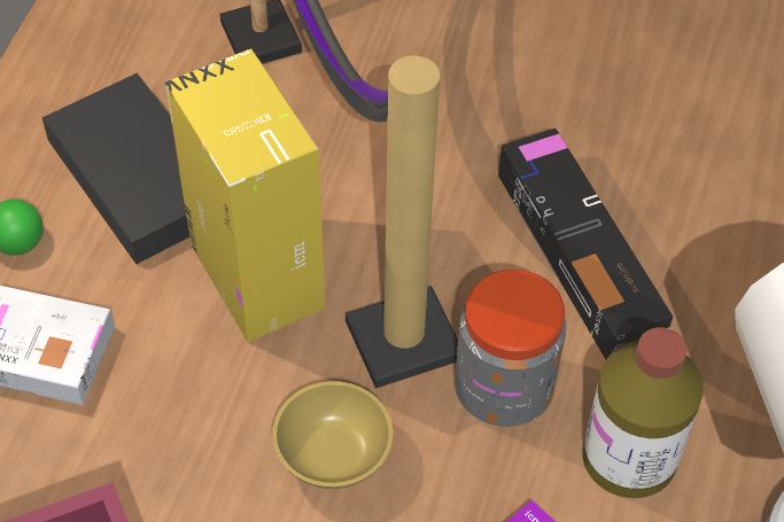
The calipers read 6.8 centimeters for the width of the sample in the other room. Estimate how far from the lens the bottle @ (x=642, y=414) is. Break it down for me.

Real span ~ 6.3 cm
Opposite edges: (595, 396), (690, 427)
Span in pixels = sqrt((690 - 595)**2 + (427 - 396)**2) = 100 px
Focal length ~ 1540 px
Distance = focal length * real span / span in pixels = 1540 * 6.3 / 100 = 97.0 cm
